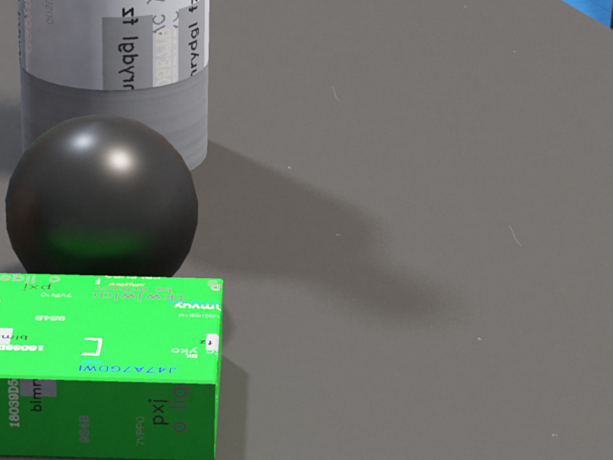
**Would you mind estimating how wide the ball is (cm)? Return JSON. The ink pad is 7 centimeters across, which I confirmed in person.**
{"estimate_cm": 6.5}

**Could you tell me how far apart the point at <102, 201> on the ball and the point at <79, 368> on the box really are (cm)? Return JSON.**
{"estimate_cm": 8.1}

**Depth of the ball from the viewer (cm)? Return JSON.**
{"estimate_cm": 71}

